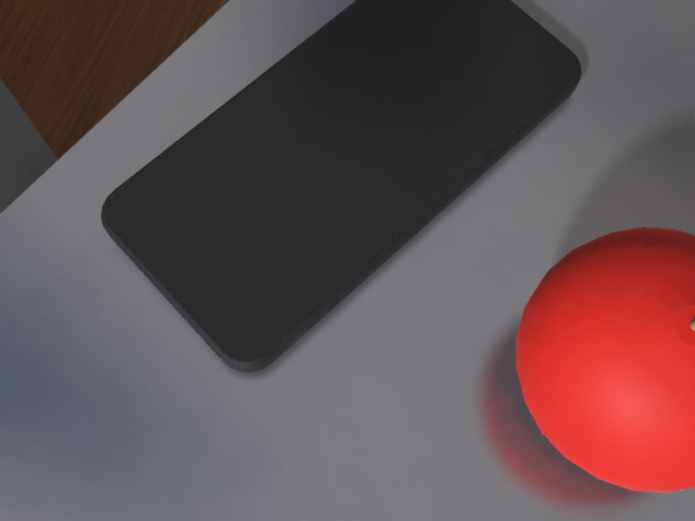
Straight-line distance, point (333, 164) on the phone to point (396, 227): 2.8cm.
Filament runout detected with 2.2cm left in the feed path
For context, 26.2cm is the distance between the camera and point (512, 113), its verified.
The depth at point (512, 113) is 26.2cm.
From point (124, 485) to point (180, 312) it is 5cm.
